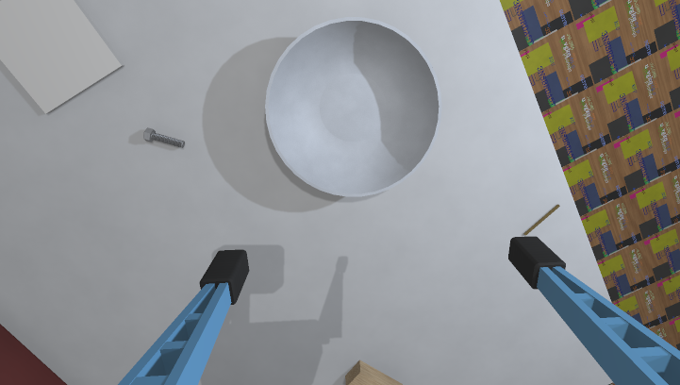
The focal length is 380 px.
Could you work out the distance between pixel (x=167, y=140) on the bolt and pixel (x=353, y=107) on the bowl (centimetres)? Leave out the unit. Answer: 19.6
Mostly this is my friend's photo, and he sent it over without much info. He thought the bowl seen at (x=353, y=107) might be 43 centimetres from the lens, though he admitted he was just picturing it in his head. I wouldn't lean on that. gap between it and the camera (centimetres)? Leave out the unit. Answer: 39.7
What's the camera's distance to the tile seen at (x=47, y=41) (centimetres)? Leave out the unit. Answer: 37.5
